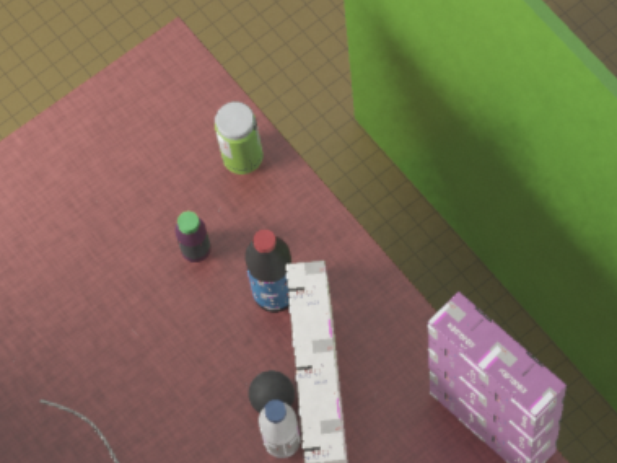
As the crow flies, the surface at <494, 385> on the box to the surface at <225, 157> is 0.63m.
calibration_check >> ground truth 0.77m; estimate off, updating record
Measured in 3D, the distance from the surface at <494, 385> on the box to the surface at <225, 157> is 0.77m.
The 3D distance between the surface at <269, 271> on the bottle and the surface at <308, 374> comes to 0.23m.
